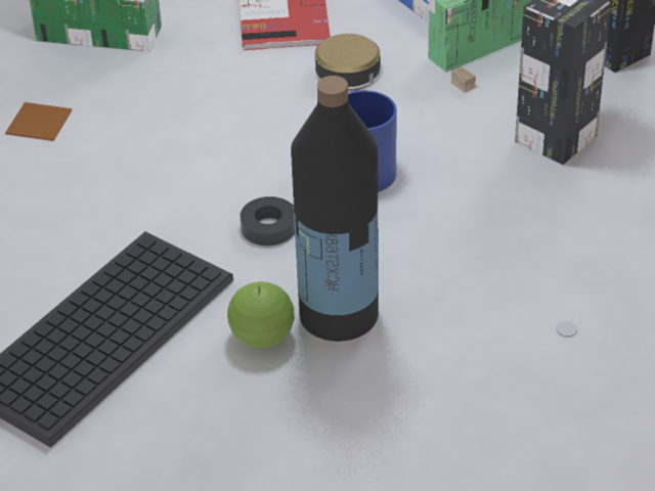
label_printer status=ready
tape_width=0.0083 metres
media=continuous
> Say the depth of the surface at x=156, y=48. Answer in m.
2.18 metres.
